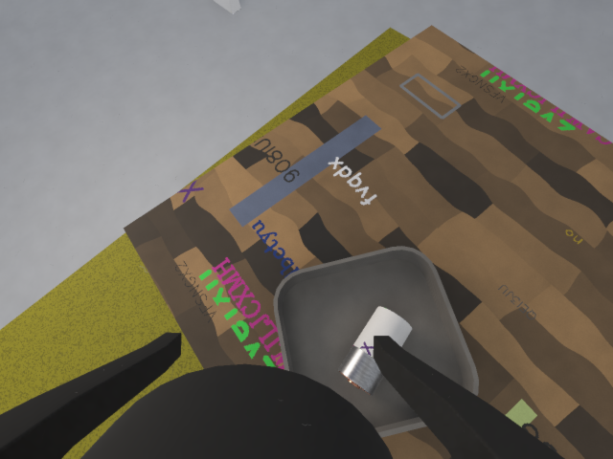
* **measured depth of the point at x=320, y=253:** 270 millimeters.
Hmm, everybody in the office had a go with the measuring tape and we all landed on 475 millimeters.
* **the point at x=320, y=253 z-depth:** 475 millimeters.
